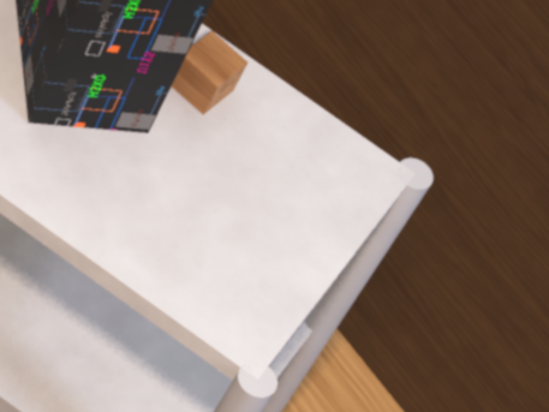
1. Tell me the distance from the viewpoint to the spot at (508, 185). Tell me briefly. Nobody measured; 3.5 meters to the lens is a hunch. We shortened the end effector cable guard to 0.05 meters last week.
Depth: 2.84 meters.
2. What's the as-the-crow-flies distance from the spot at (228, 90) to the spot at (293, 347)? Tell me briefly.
Approximately 0.2 meters.
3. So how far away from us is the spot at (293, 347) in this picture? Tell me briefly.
1.52 meters, roughly.
